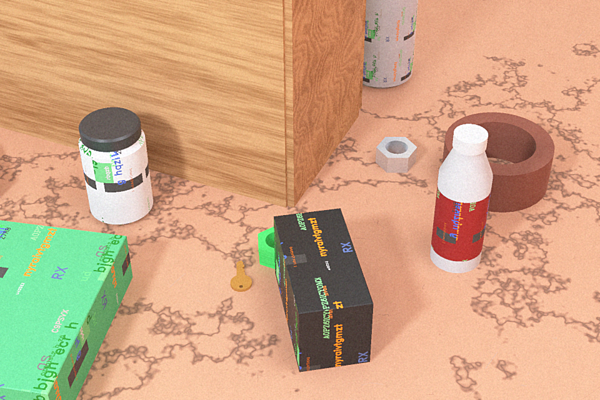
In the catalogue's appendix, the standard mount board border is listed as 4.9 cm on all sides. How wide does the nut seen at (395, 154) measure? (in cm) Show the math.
Distance from the camera ≈ 106.3 cm
Edge pixels: (375, 154), (415, 154)
Size in the image = 415 - 375 = 40 px
Focal length ≈ 980 px
True size = distance from the camera * size in the image / focal length = 106.3 * 40 / 980 = 4.3 cm
